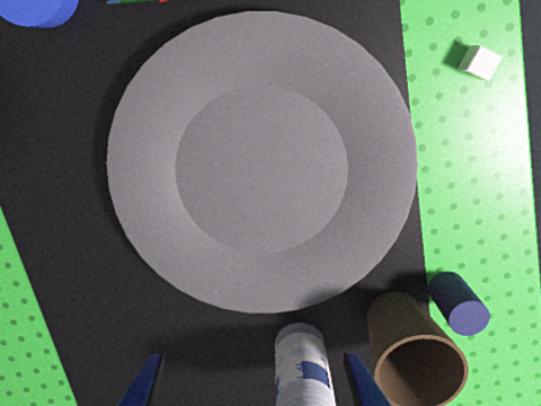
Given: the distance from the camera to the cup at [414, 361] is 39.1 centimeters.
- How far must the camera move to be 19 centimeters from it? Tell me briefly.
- It works out to 20.1 centimeters.
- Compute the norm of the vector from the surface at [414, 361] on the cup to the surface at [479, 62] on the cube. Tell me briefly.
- Straight line: 23.6 centimeters.
